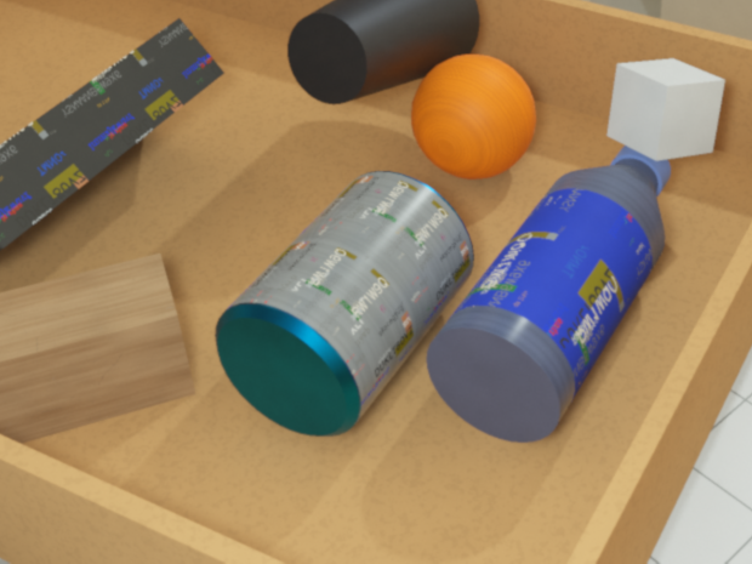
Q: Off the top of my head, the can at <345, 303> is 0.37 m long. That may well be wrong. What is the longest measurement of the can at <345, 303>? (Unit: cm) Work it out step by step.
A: Depth ≈ 56.1 cm
Opposite edges: (252, 406), (448, 203)
Span in the image = √((448 - 252)² + (406 - 203)²) = 282 px
Focal length ≈ 1240 px
True span = depth · span in the image / focal length = 56.1 · 282 / 1240 = 12.8 cm
